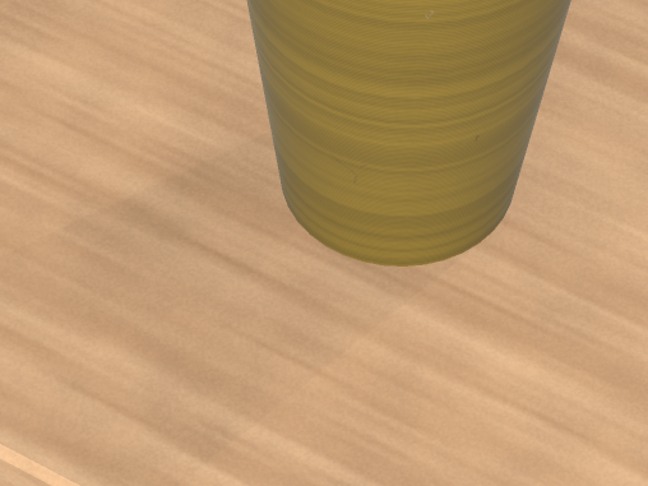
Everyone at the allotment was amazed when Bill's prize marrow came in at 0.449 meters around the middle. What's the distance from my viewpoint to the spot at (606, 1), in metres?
0.623 meters
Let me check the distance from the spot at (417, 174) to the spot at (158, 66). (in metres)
0.093 meters
